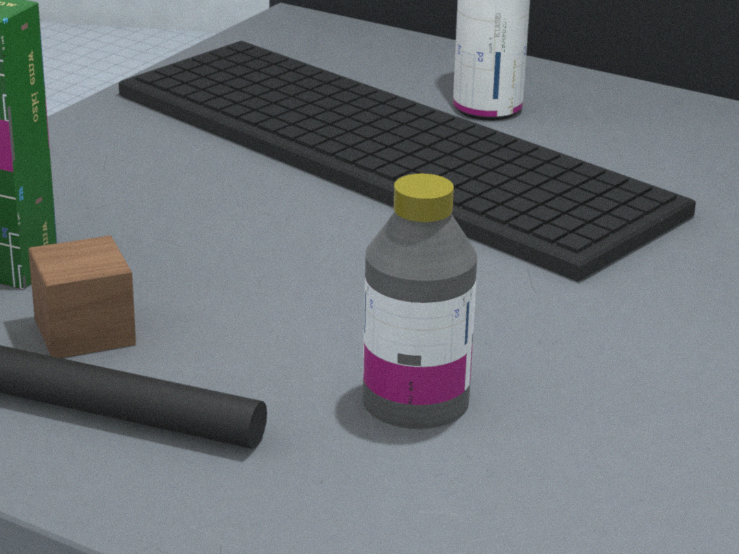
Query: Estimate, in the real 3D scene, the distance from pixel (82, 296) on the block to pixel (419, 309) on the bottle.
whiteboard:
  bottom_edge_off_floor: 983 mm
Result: 199 mm
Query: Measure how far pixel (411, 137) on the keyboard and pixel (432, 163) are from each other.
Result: 44 mm
